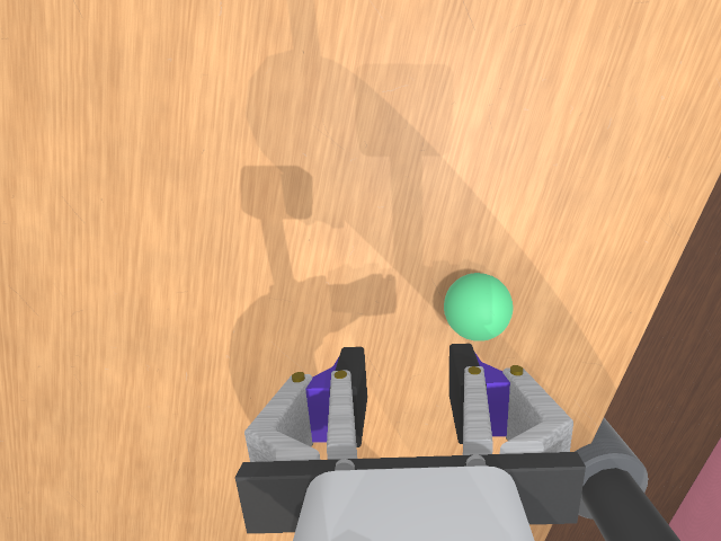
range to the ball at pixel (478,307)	27 centimeters
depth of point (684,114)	27 centimeters
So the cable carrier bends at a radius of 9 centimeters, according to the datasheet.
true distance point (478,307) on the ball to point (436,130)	14 centimeters
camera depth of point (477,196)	30 centimeters
